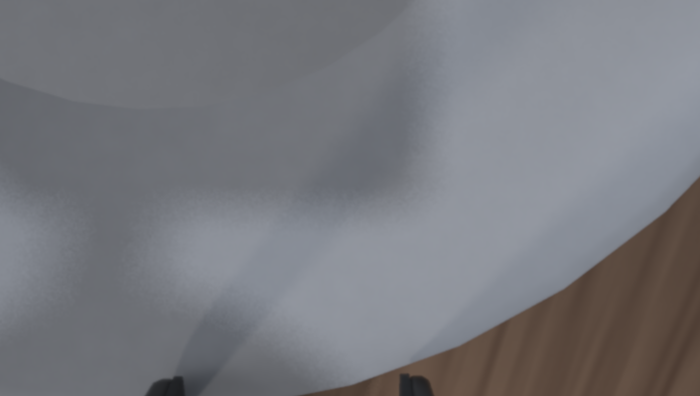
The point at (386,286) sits 4.4 inches from the camera.
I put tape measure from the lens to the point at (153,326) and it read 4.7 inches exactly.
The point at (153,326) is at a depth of 4.7 inches.
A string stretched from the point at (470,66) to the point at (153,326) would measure 2.6 inches.
